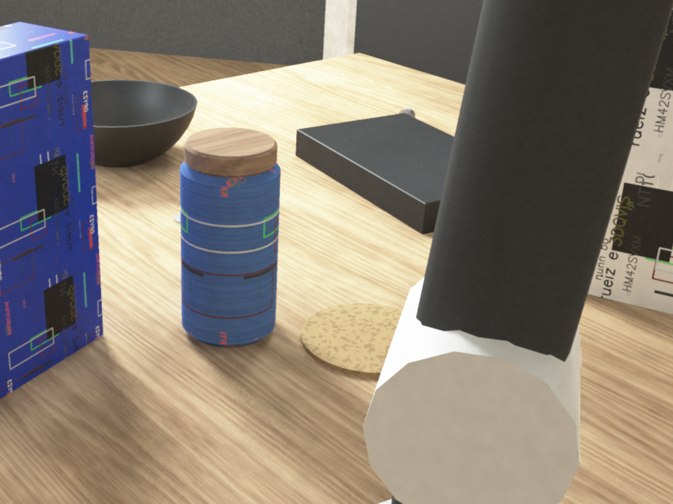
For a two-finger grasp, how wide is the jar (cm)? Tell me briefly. Just about 6.8 cm.
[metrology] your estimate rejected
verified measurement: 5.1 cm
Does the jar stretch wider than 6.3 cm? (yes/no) No.
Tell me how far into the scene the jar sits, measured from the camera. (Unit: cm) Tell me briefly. The depth is 52 cm.
